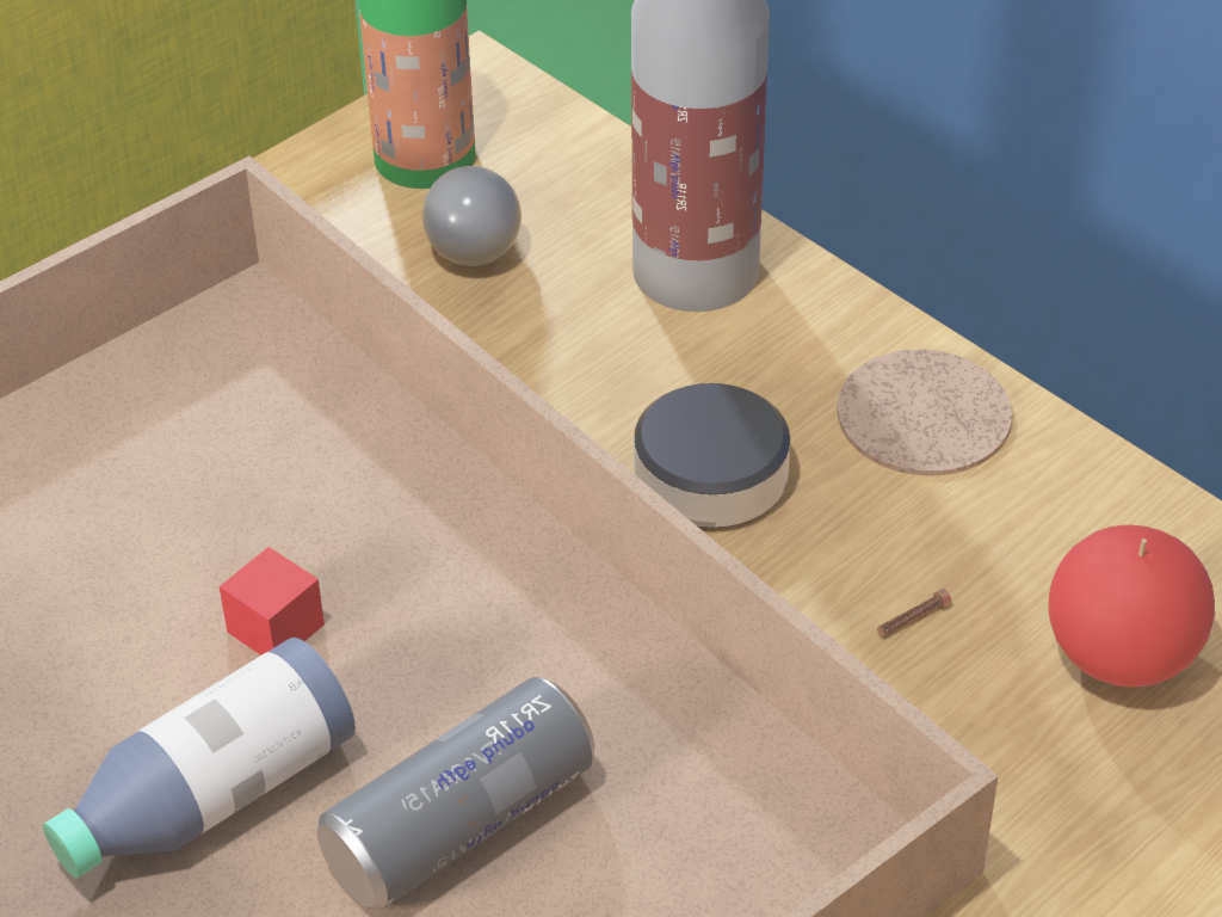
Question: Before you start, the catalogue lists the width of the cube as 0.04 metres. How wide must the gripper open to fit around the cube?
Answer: In reality, the cube is 0.04 metres wide.

